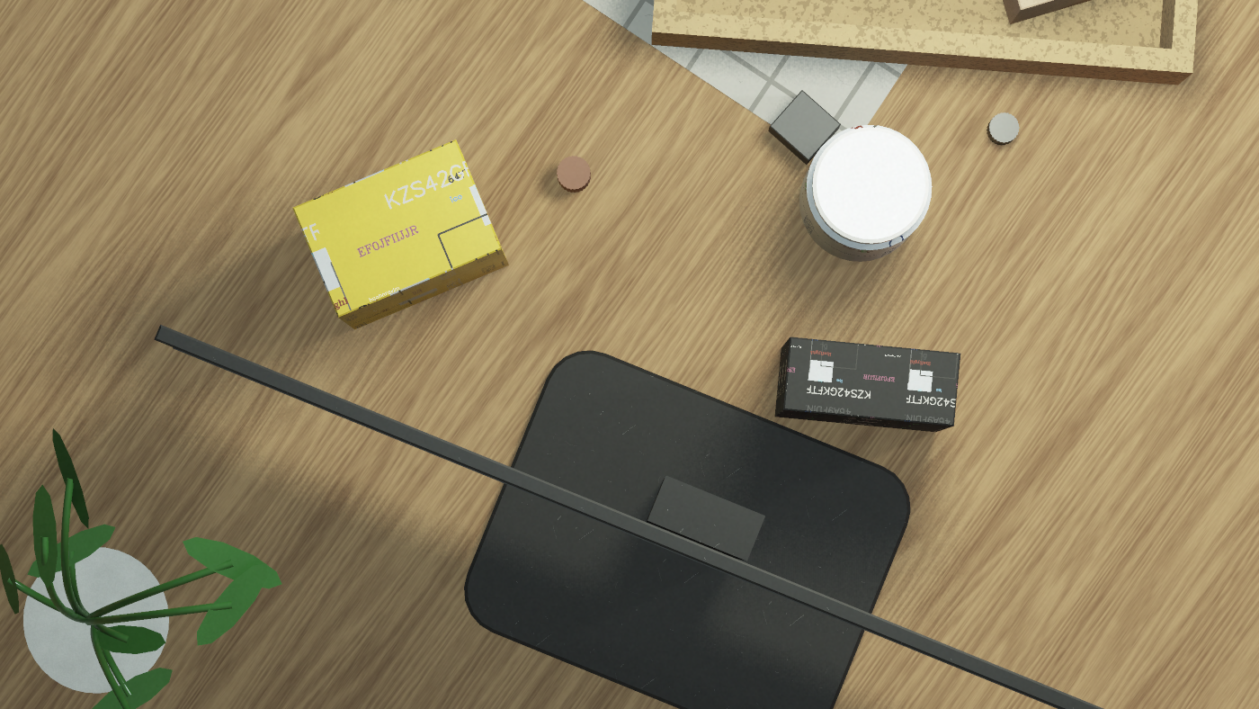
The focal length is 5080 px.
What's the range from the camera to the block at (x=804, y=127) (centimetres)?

285 centimeters

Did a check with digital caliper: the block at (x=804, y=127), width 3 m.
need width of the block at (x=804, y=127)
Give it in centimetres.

About 3 centimeters, going by the photo. Is 3 m a typo?

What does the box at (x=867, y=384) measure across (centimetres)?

4 centimeters

